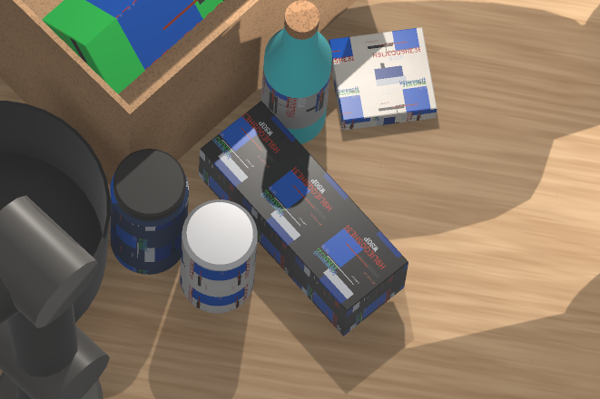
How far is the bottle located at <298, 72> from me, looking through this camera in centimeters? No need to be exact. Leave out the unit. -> 419
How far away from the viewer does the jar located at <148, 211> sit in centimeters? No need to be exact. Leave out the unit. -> 415
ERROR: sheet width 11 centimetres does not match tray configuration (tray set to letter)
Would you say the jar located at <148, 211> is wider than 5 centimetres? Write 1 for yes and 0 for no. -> 1
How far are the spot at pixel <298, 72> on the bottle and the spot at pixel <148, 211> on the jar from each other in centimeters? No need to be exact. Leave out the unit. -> 18
